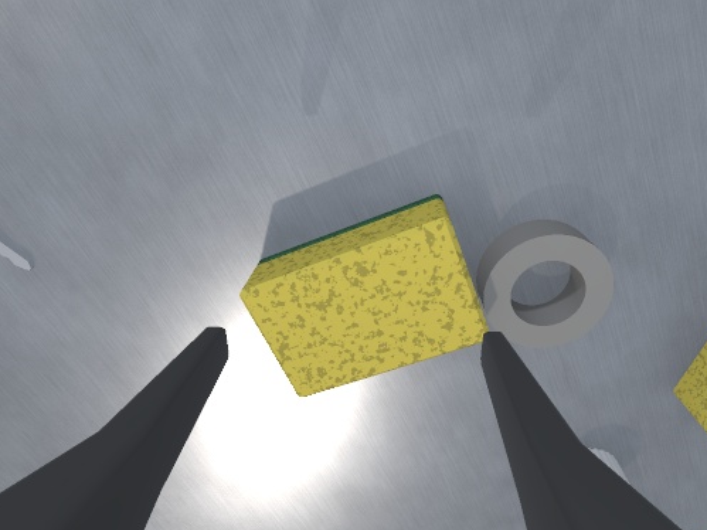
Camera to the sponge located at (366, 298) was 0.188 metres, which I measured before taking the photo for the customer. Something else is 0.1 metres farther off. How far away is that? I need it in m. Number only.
0.288
